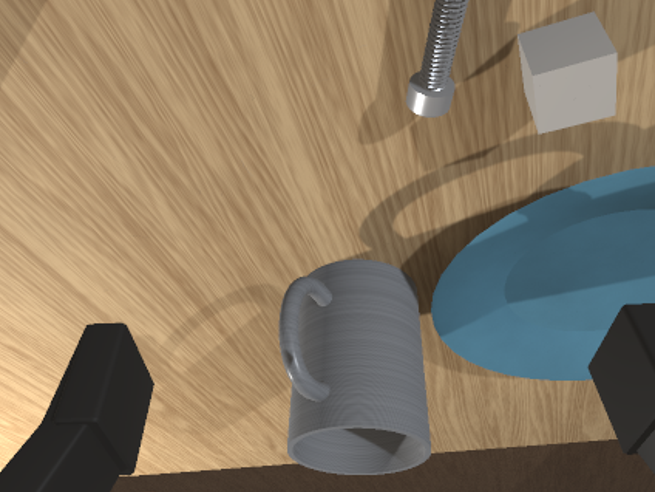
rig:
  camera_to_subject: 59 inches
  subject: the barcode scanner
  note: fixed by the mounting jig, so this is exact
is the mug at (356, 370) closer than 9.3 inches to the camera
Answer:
no
